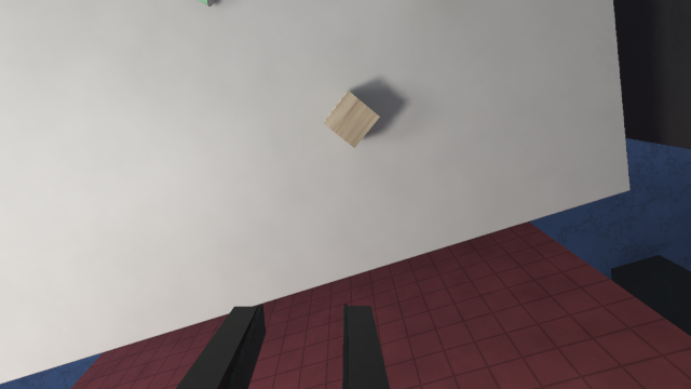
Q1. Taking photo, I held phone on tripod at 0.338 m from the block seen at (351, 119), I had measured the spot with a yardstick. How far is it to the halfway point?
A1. 0.169 m

